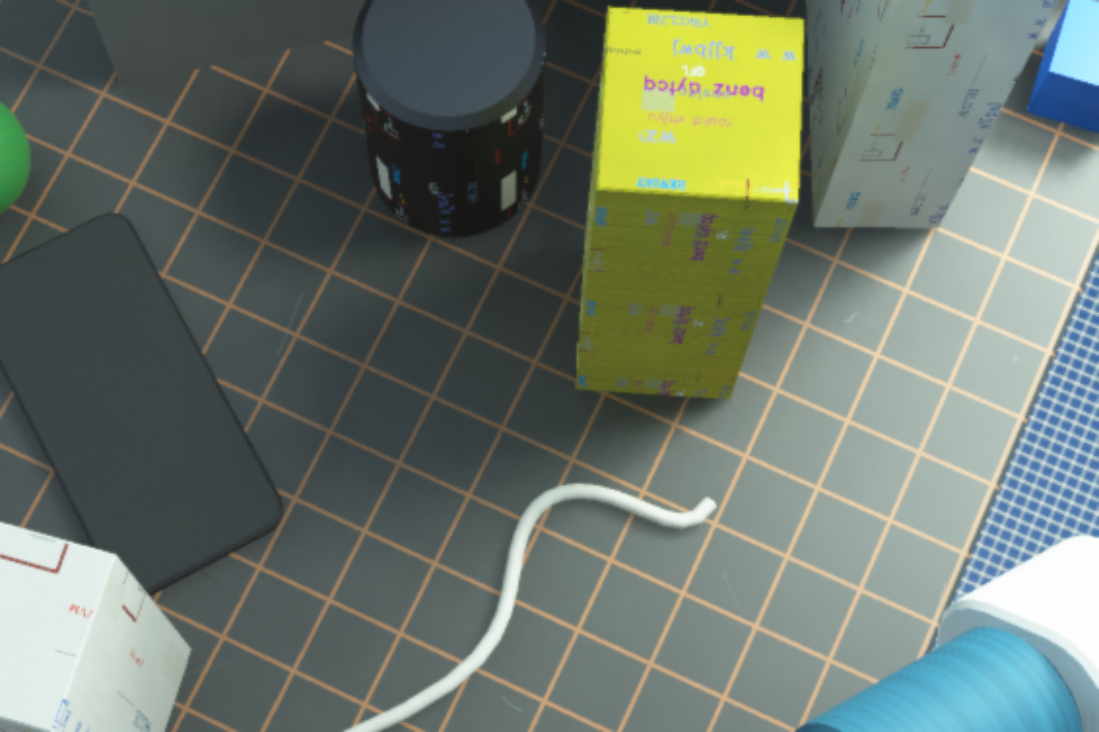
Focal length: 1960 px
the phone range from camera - 32.1 inches.
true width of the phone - 3 inches.
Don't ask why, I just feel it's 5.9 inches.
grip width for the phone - 3 inches.
